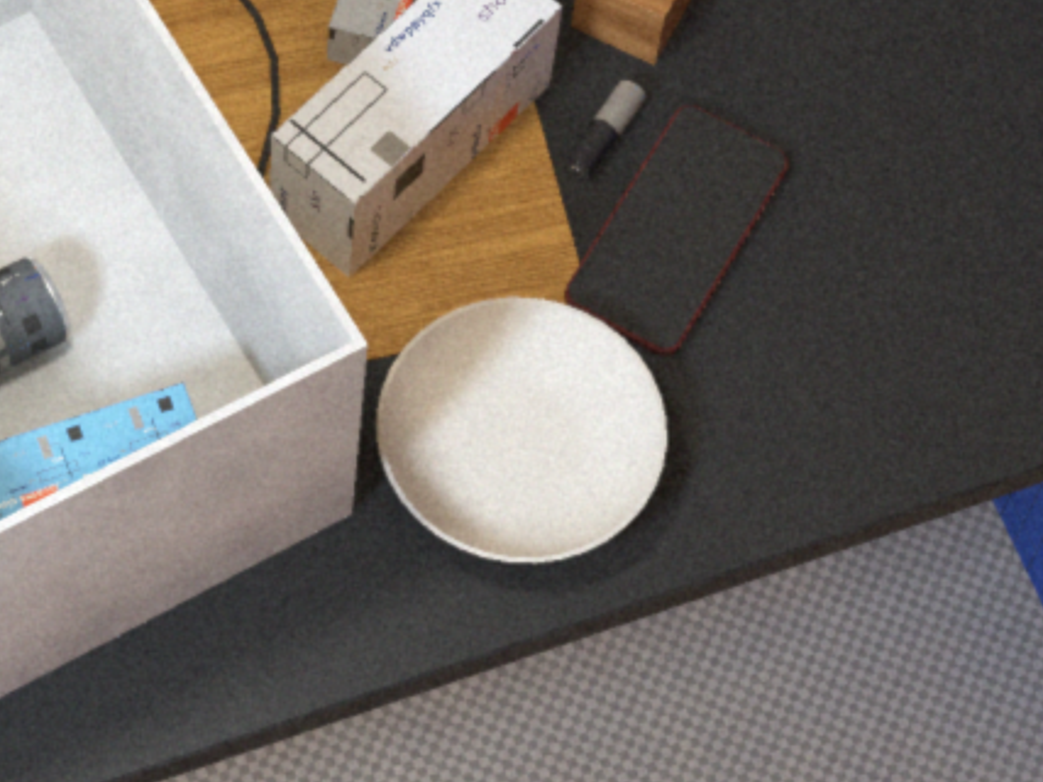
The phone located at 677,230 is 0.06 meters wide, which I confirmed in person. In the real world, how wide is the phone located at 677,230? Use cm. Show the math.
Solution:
Real span = 6.0 cm (your figure)
There's nothing to calculate: the width is 6.0 cm.
